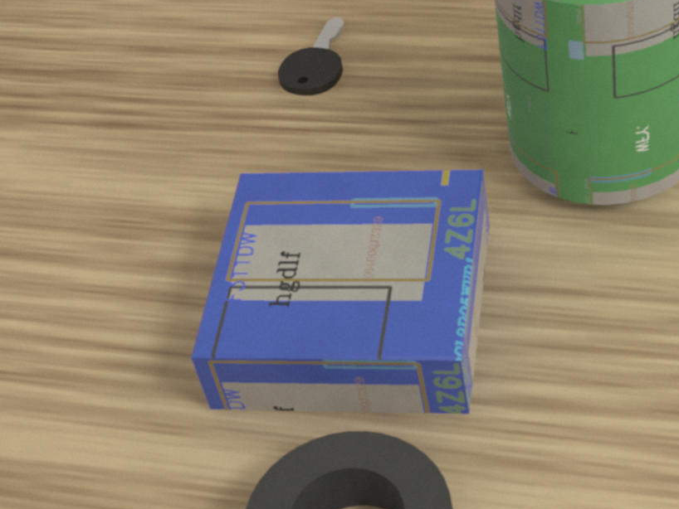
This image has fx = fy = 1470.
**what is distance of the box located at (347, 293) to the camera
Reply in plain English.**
The range from the camera to the box located at (347, 293) is 44 centimetres.

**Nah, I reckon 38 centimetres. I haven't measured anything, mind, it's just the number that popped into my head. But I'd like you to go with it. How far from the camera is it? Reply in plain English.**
The camera sees the box located at (347, 293) at a depth of 44 centimetres.

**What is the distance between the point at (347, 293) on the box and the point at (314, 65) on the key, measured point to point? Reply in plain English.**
The distance from the point at (347, 293) on the box to the point at (314, 65) on the key is 14 centimetres.

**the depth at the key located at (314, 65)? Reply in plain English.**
The camera is separated from the key located at (314, 65) by 56 centimetres.

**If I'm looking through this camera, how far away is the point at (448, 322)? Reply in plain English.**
Relative to the camera, the point at (448, 322) sits at a depth of 43 centimetres.

